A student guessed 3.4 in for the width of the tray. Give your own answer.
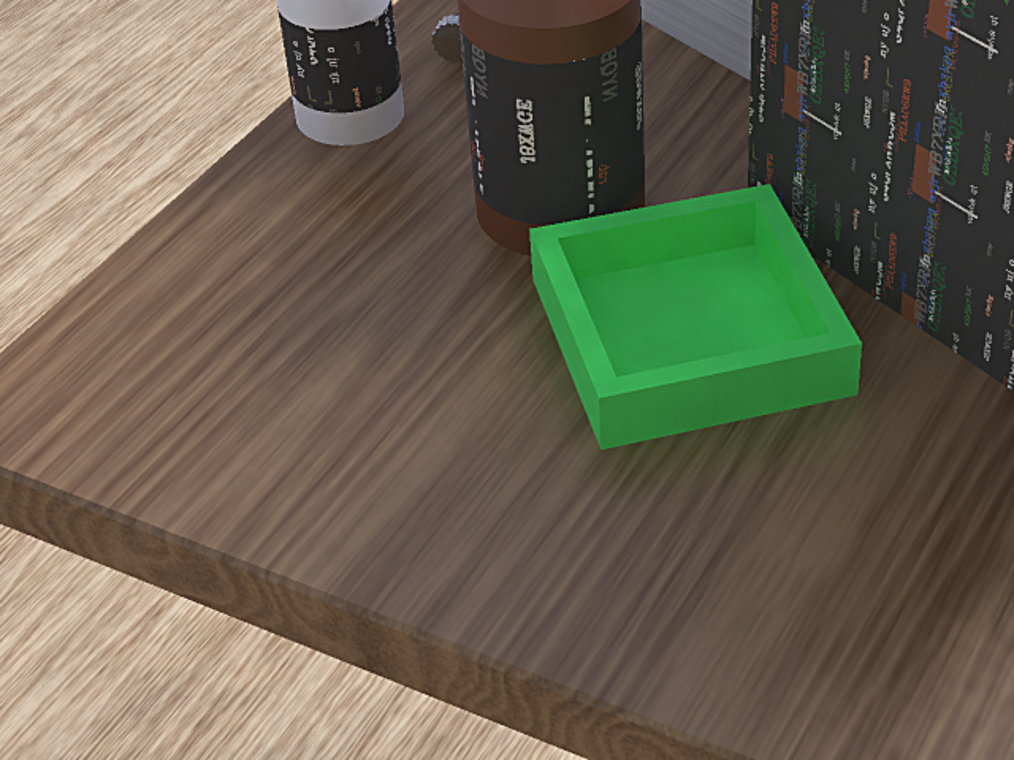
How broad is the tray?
~3.6 in.
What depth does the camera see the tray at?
~26.6 in.
